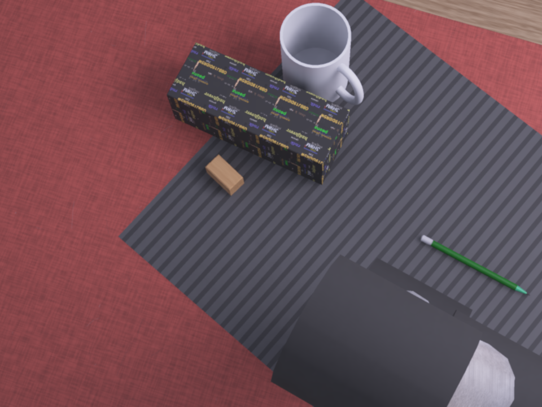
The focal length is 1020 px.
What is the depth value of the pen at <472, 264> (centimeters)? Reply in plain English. The depth of the pen at <472, 264> is 114.7 centimetres.
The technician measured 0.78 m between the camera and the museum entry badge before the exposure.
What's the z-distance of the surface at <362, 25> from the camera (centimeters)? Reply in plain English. The surface at <362, 25> is at a depth of 124.6 centimetres.
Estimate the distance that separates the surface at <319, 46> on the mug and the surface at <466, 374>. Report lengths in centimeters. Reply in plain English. The surface at <319, 46> on the mug and the surface at <466, 374> are 62.9 centimetres apart.
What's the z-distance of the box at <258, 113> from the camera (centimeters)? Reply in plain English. The camera sees the box at <258, 113> at a depth of 113.9 centimetres.
